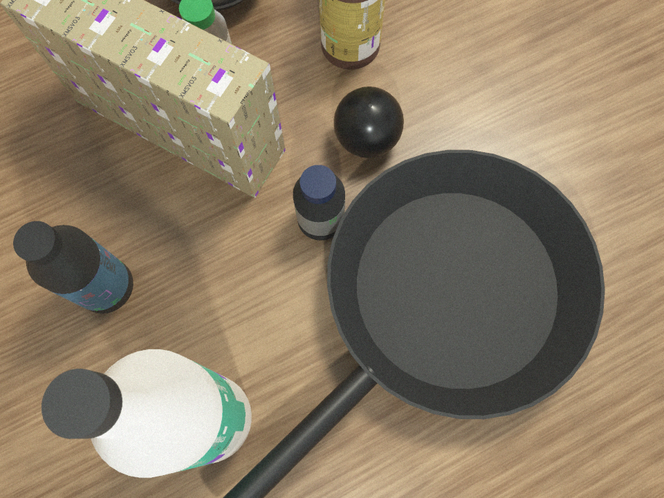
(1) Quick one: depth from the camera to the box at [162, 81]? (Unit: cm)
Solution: Approximately 48.5 centimeters.
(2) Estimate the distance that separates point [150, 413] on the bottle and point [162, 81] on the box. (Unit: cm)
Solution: I get 26 centimeters.
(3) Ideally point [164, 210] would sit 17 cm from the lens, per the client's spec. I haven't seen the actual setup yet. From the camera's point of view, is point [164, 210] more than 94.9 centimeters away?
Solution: No
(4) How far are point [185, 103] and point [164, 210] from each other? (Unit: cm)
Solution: Roughly 16.6 centimeters.
